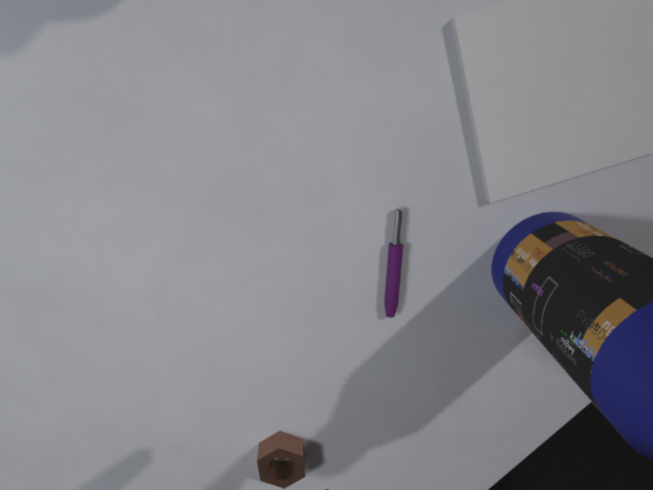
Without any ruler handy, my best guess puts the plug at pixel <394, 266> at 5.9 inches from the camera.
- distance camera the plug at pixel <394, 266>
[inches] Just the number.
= 9
